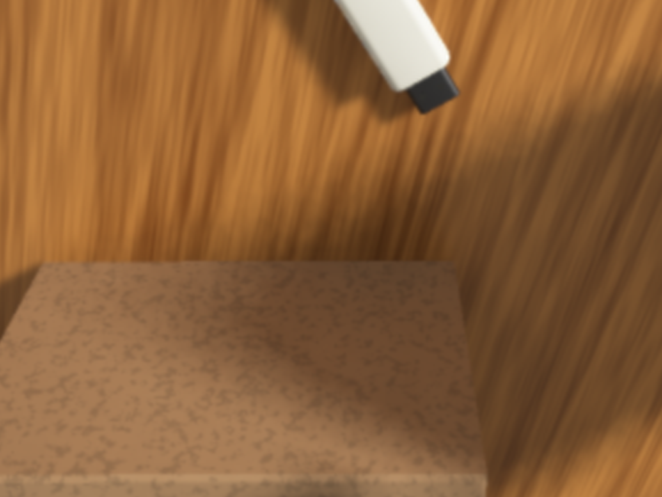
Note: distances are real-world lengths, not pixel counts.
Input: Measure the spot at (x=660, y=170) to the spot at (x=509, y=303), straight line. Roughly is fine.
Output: 0.04 m
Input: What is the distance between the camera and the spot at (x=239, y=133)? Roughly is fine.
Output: 0.18 m
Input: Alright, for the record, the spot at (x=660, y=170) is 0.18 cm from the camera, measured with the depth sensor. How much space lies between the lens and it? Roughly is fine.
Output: That 0.18 cm doesn't fit this picture. I'd estimate 0.18 m.
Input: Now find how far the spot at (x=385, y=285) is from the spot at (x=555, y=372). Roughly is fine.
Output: 0.05 m
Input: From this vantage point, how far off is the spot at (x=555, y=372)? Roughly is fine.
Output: 0.21 m
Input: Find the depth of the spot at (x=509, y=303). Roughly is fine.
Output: 0.2 m
